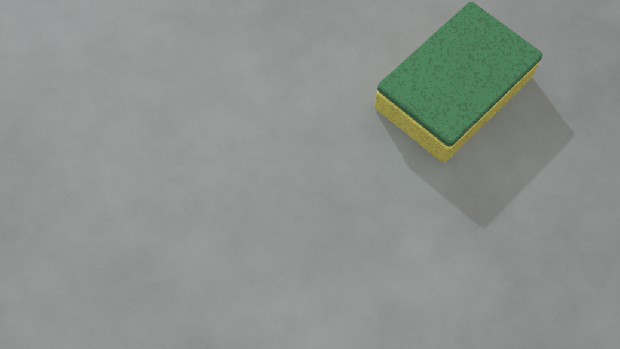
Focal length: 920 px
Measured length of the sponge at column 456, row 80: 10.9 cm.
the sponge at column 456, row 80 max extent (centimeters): 10.9
